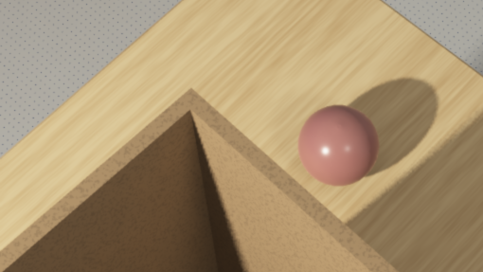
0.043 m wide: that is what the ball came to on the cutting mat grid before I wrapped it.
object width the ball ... 0.043 m
